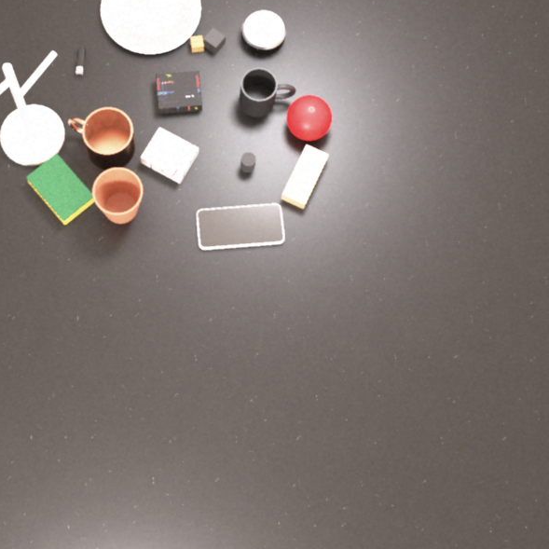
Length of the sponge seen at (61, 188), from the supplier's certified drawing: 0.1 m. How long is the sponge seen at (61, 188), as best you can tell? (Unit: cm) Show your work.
Real span = 10.0 cm, as given
Answer: 10.0 cm
